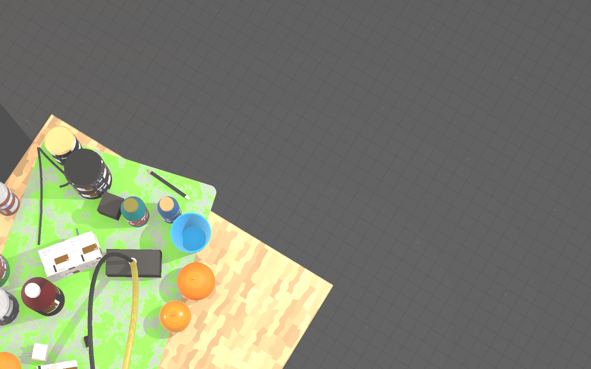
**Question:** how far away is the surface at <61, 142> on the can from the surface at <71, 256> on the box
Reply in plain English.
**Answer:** Just about 0.25 metres.

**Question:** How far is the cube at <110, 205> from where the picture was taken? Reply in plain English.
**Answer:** The cube at <110, 205> sits about 2.74 metres away.

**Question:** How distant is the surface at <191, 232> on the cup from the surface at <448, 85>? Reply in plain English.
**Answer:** I get 1.34 metres.

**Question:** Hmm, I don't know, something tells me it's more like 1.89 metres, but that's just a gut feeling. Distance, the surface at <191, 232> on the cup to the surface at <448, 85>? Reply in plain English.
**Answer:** Looks like 1.34 metres.

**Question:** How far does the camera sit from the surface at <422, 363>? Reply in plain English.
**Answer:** The camera is 3.66 metres from the surface at <422, 363>.

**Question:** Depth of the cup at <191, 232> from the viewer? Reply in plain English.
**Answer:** Around 2.77 metres.

